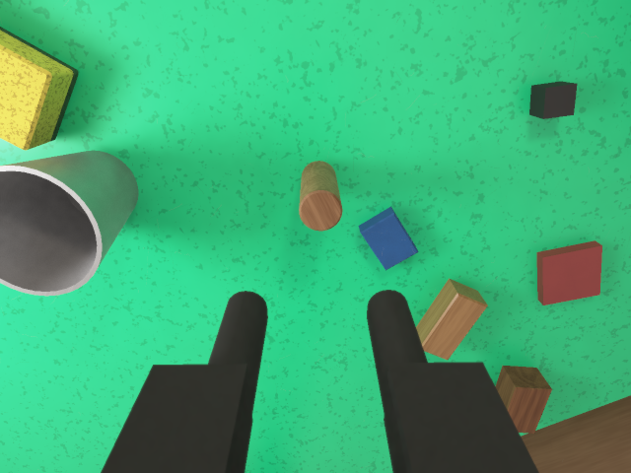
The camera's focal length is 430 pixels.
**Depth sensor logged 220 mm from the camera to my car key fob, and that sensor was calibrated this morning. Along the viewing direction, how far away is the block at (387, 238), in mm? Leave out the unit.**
331

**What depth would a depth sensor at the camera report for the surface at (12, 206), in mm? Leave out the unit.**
277

